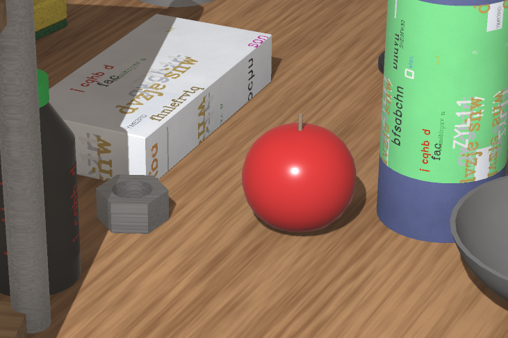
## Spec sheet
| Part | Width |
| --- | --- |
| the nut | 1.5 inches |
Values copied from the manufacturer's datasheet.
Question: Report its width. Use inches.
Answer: According to the information above, 1.5 inches.

